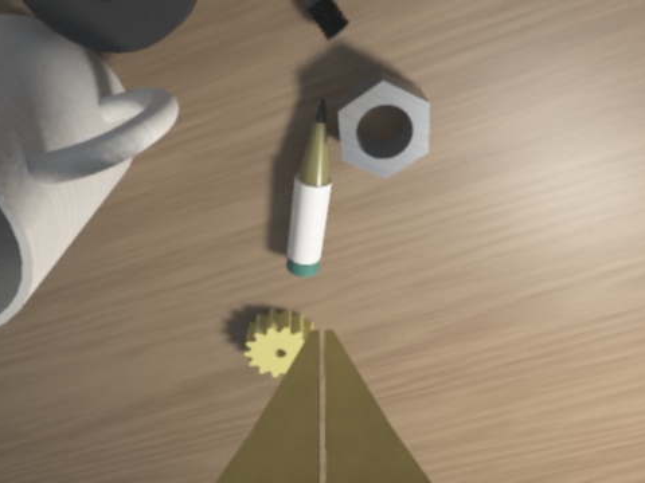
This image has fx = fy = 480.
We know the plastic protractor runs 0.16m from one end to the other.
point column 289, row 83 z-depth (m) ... 0.21
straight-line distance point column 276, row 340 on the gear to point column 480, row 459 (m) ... 0.22
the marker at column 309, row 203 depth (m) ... 0.23
